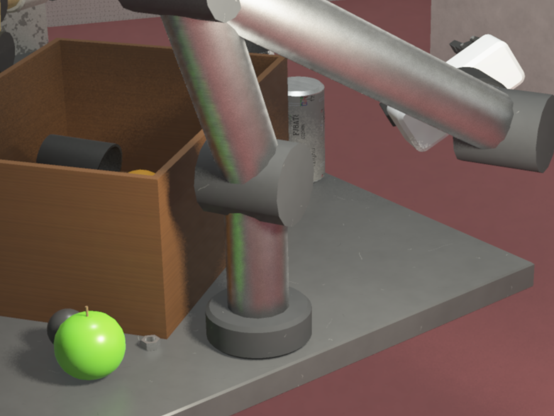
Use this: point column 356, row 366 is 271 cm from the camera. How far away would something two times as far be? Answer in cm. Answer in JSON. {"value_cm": 542}
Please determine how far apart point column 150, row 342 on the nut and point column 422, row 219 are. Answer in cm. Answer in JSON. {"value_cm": 42}
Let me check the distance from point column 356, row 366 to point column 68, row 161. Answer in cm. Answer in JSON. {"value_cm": 123}
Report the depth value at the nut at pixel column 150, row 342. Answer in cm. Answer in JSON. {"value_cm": 141}
